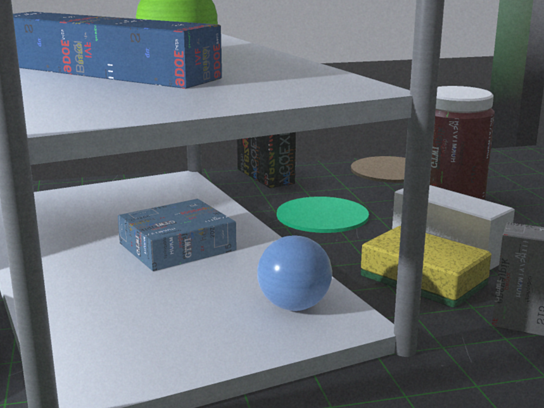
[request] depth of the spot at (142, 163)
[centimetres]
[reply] 305
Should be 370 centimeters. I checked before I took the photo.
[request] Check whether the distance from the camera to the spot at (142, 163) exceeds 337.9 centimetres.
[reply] Yes
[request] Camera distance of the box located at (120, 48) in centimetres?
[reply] 61.9
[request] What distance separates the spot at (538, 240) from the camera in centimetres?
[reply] 65.3
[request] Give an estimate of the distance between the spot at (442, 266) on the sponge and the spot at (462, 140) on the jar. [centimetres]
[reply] 27.3
